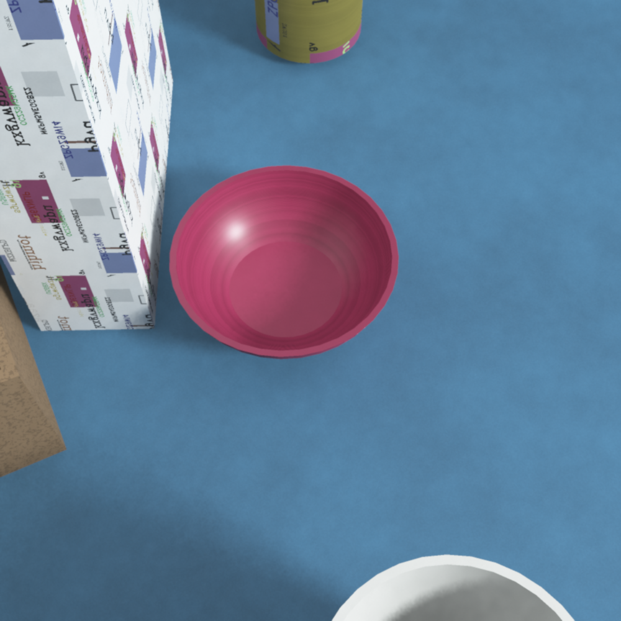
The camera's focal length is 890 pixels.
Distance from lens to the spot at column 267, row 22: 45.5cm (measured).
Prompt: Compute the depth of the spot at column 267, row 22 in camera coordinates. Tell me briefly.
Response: From what you told me, 45.5cm.

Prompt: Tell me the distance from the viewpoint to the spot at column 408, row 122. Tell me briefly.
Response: 45.4cm.

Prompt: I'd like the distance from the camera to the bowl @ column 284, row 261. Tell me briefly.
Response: Depth: 40.6cm.

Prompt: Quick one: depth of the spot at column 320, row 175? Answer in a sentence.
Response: The camera is 39.8cm from the spot at column 320, row 175.

